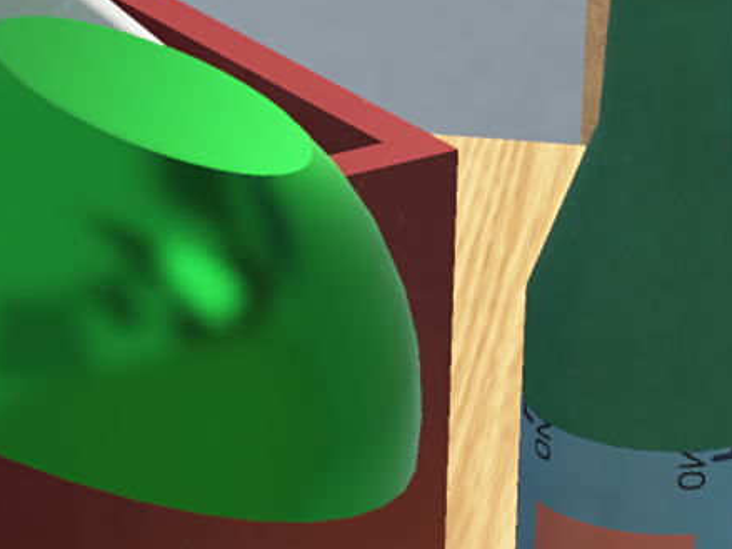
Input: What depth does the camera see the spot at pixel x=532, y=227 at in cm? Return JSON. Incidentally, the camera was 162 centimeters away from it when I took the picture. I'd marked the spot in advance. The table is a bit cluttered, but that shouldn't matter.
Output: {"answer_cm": 162}
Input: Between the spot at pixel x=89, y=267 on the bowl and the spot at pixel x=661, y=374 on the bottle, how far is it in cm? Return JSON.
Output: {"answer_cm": 60.4}
